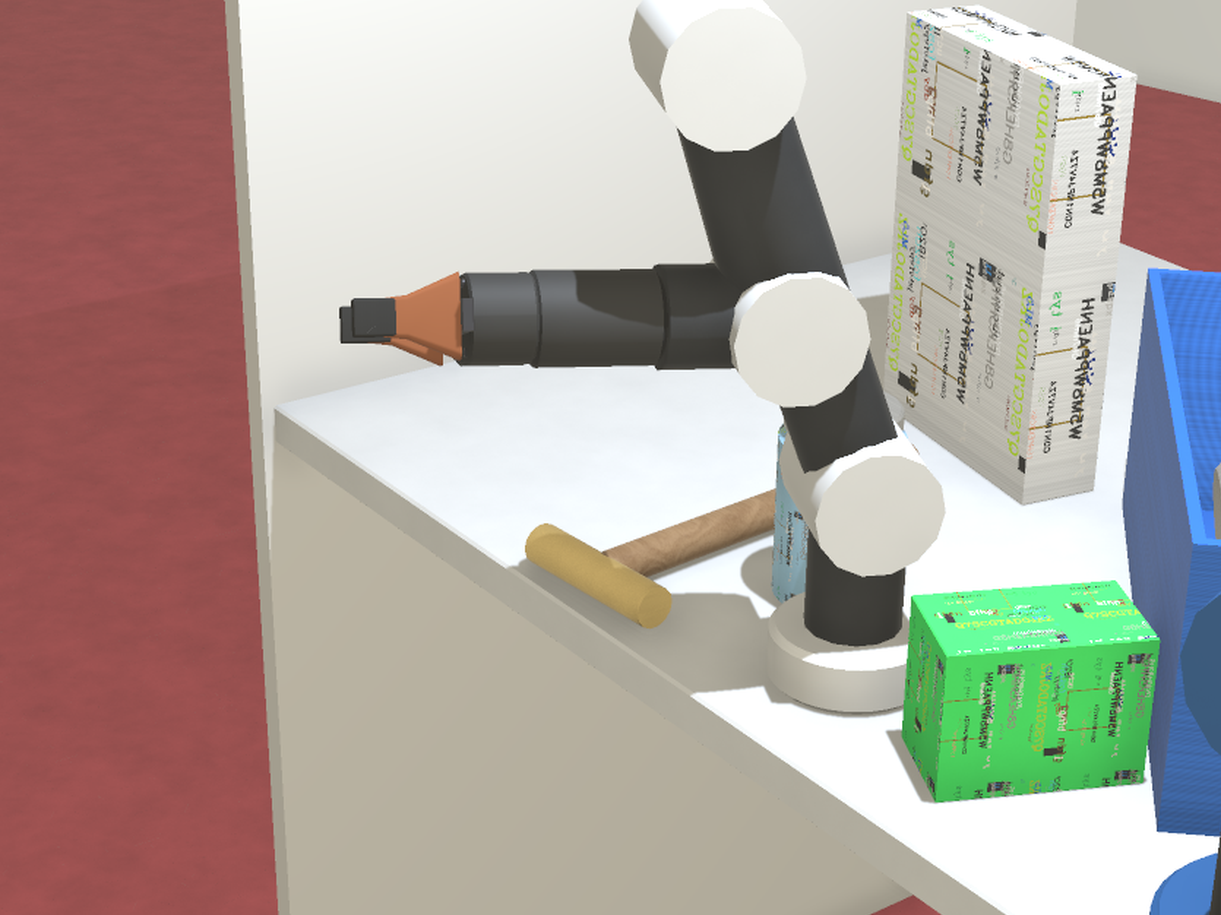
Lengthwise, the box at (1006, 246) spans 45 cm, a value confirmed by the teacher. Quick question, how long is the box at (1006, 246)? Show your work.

Physical size: about 45.0 cm (as stated)
There's nothing to calculate: the length is 45.0 cm.
